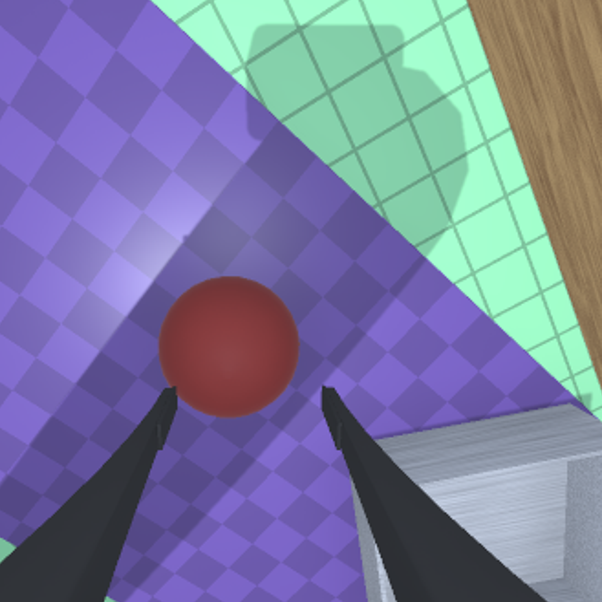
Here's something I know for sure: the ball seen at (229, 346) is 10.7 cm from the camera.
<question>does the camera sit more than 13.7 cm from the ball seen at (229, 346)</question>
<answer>Nope.</answer>
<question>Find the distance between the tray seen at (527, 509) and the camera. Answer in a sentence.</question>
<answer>The depth is 20.2 cm.</answer>
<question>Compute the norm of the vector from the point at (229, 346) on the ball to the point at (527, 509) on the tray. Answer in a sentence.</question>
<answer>I get 18.6 cm.</answer>
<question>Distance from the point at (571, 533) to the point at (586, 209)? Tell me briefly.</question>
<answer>41.4 cm</answer>
